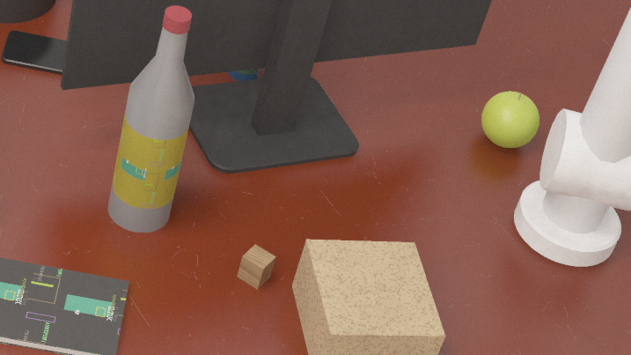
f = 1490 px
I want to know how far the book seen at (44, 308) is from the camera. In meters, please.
1.67 m
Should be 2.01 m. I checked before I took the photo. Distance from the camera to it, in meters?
2.01 m
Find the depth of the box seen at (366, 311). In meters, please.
2.02 m
